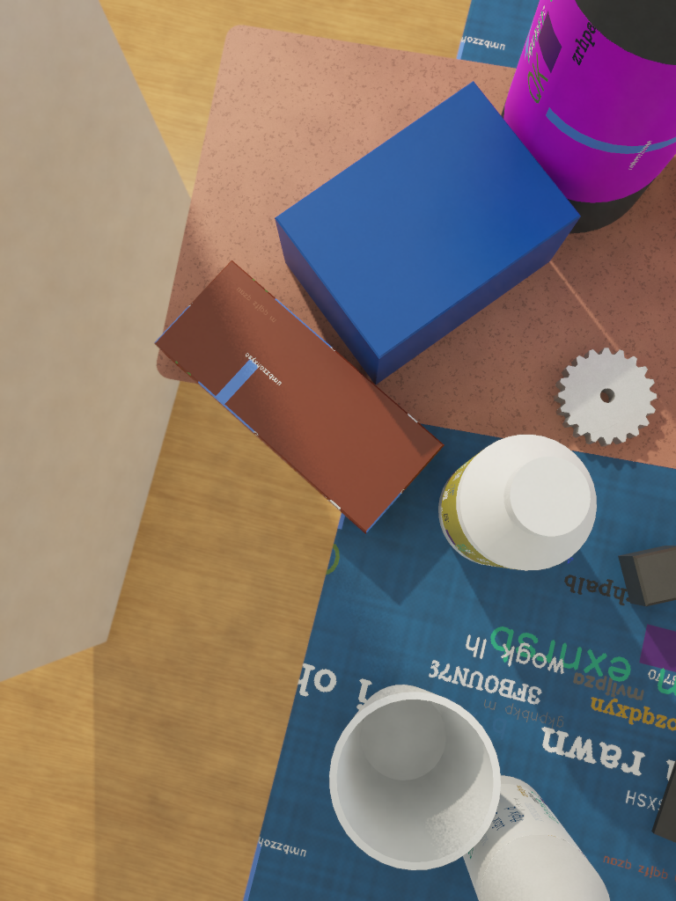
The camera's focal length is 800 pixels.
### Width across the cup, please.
~70 mm

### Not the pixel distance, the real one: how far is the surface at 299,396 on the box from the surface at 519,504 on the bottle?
~144 mm

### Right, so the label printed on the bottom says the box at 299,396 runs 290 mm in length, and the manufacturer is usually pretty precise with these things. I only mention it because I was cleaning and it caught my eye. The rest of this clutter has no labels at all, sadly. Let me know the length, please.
290 mm

